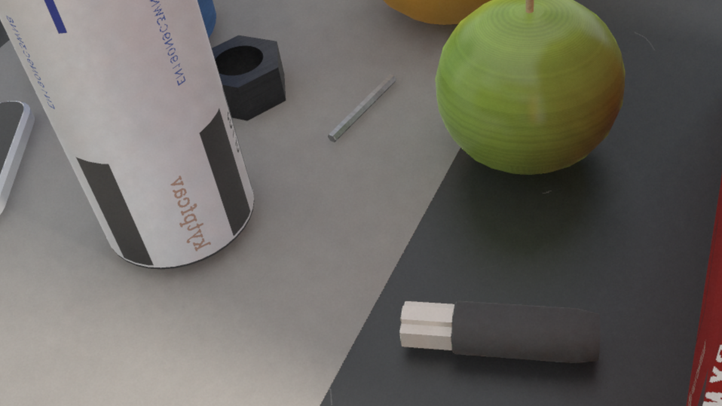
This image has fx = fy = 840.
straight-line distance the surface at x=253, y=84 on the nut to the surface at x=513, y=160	11.2 cm
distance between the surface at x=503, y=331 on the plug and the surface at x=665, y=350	4.7 cm
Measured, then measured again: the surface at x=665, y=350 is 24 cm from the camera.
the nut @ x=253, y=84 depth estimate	32.9 cm
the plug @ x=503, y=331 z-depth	23.6 cm
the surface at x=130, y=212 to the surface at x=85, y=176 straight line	1.7 cm
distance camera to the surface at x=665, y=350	24 cm
